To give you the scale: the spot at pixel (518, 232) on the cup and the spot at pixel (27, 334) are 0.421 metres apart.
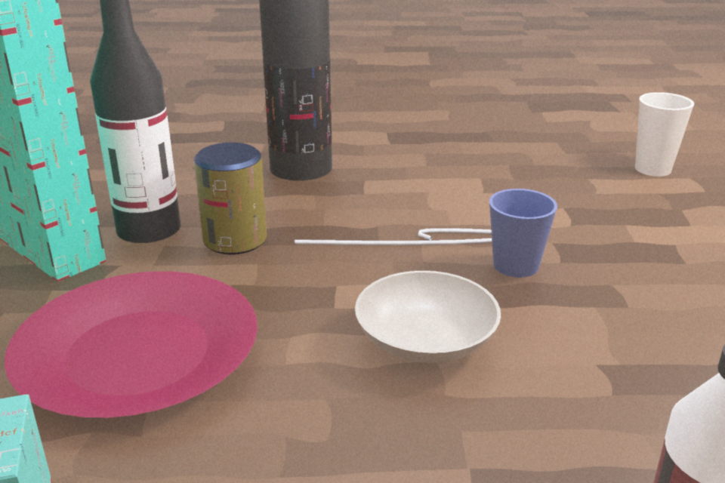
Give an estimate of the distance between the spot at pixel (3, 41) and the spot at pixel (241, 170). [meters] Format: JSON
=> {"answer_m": 0.222}
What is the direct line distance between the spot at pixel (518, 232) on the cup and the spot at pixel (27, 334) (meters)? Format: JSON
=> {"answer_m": 0.421}
